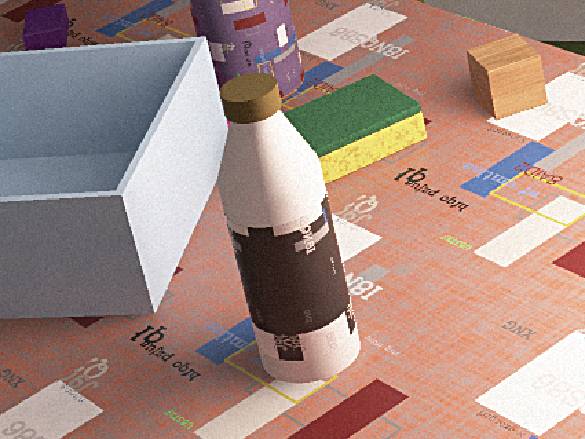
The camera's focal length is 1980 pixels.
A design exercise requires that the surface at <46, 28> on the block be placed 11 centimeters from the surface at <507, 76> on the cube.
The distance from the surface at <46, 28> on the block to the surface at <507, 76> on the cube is 40 centimeters.
